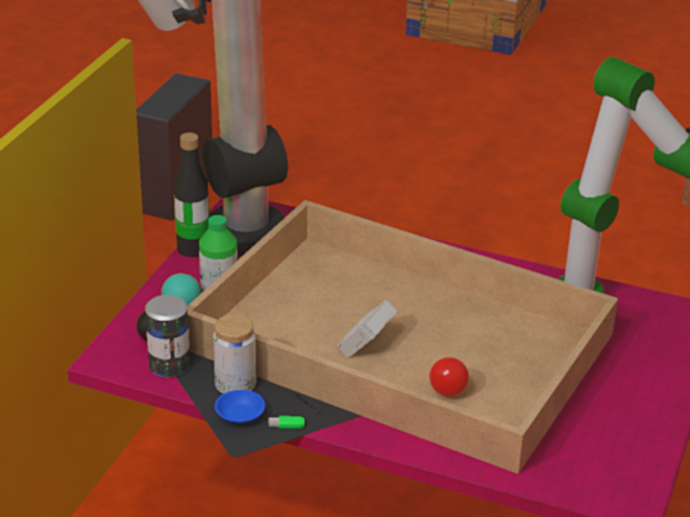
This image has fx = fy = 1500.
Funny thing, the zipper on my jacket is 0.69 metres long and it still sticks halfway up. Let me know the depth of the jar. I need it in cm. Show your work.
Real span ≈ 11.8 cm
Opposite edges: (234, 315), (234, 389)
Span in the image = 389 − 315 = 74 px
Depth = focal length × real span / span in the image = 1500 × 11.8 / 74 = 239.2 cm
